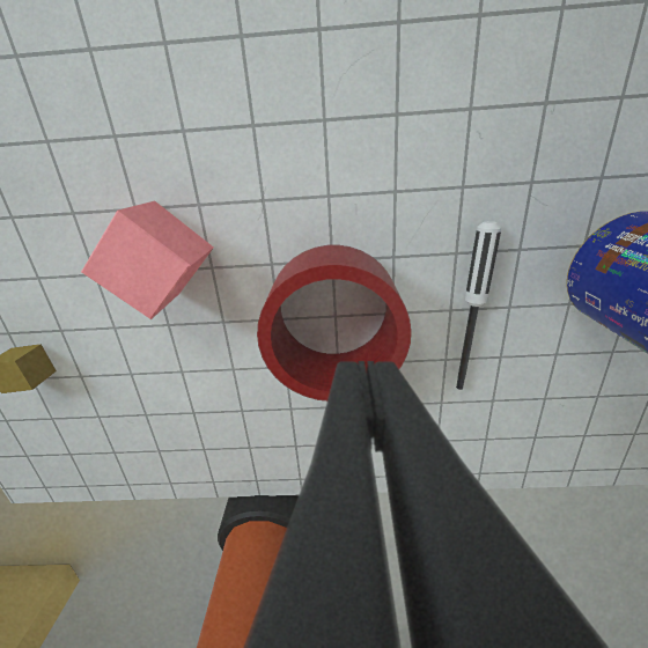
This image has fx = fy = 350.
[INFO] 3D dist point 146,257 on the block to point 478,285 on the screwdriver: 202 mm
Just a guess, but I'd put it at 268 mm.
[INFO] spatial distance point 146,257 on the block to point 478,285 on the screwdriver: 202 mm
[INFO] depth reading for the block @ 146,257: 193 mm
